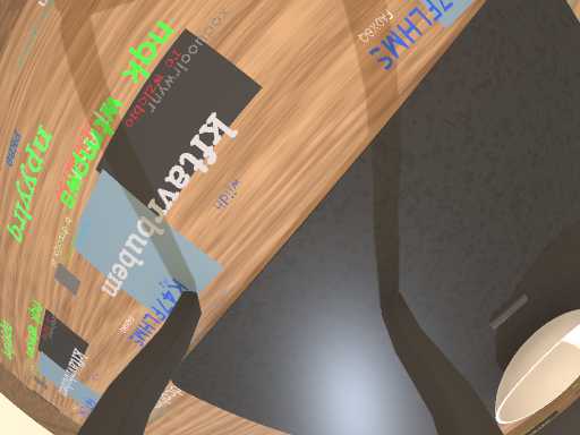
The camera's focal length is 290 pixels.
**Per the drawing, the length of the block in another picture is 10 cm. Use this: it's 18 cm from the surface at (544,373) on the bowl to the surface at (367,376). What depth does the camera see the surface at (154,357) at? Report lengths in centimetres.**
9 cm.

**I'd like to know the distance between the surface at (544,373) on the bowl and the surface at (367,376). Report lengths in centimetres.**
It comes to 18 cm.

